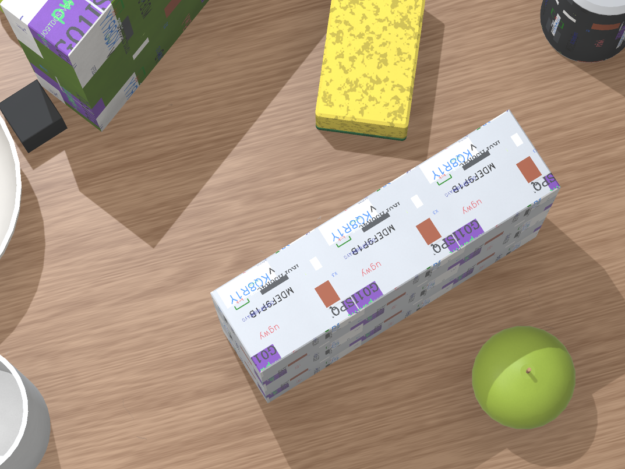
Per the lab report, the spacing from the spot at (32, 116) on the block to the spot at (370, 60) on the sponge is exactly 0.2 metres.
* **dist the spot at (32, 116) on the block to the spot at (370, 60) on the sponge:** 0.2 metres.
